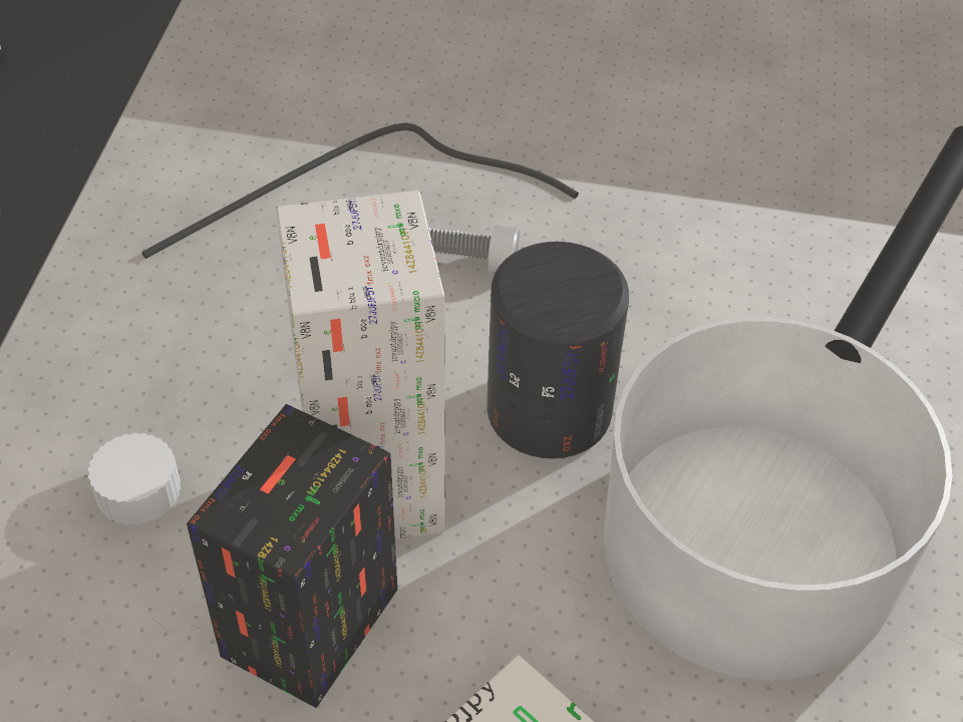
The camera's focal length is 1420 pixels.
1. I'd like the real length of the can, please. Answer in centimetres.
12.4 centimeters
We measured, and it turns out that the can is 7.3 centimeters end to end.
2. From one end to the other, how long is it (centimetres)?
7.3 centimeters
